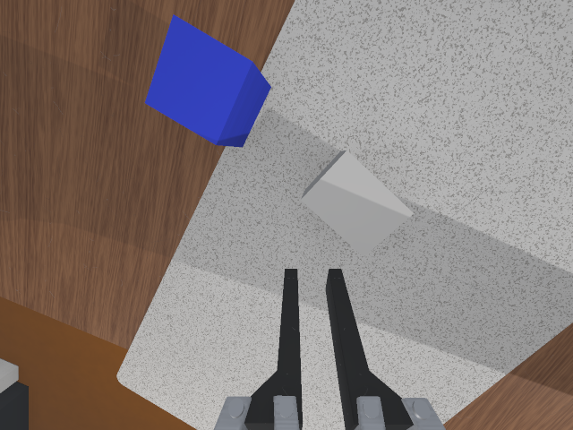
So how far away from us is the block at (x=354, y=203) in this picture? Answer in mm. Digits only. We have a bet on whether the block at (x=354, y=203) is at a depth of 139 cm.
117
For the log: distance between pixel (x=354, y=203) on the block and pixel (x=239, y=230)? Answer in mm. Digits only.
89
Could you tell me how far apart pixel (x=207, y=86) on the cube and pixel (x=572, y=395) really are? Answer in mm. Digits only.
315
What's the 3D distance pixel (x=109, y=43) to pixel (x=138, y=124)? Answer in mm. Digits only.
51
